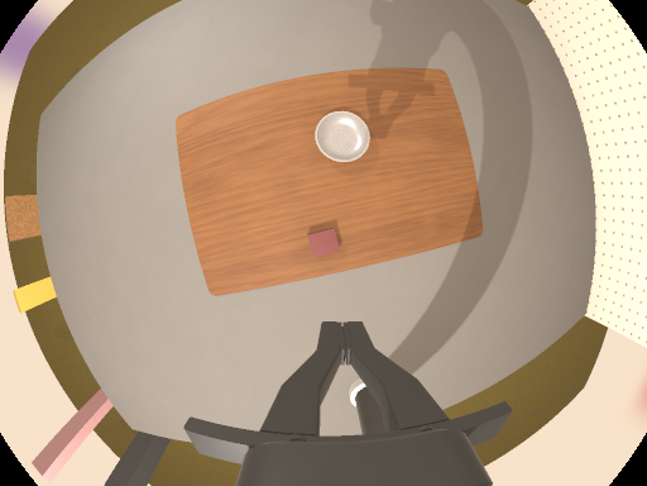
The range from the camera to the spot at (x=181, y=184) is 34 cm.
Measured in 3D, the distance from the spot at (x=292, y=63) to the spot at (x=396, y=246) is 36 cm.
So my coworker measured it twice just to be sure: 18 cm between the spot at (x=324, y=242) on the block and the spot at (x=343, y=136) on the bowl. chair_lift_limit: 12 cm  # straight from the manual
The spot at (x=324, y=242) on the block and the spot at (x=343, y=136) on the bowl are 18 cm apart.
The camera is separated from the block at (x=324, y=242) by 37 cm.
